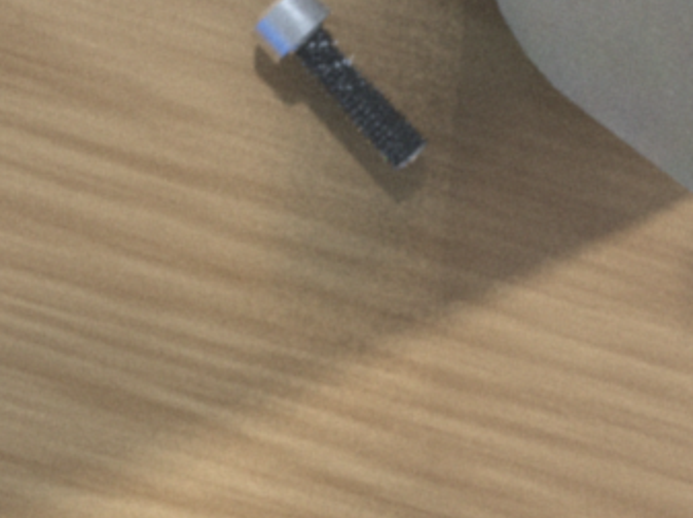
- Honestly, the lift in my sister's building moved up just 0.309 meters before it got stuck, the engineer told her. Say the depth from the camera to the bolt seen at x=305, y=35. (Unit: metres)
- The bolt seen at x=305, y=35 has a depth from the camera of 0.111 meters.
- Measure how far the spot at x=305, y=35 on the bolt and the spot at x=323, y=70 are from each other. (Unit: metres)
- The vector from the spot at x=305, y=35 on the bolt to the spot at x=323, y=70 has a length of 0.005 meters.
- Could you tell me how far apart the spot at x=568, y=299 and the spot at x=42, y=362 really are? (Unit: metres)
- From the spot at x=568, y=299 to the spot at x=42, y=362 it is 0.07 meters.
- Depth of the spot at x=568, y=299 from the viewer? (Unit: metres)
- The spot at x=568, y=299 is at a depth of 0.125 meters.
